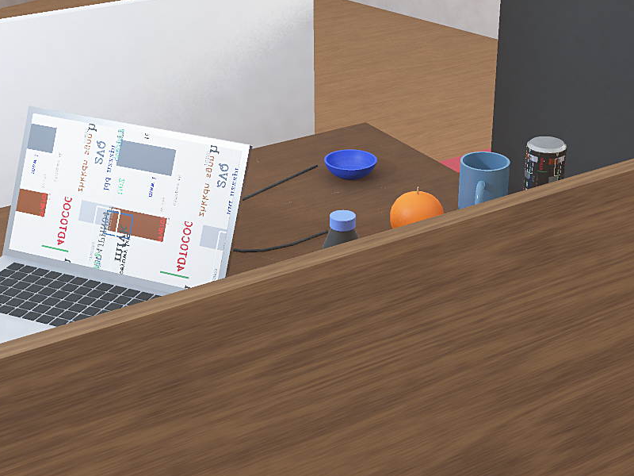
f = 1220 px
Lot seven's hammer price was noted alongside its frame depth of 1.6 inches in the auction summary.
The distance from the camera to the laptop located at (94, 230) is 61 inches.
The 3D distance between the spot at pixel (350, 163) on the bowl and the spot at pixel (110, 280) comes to 19 inches.
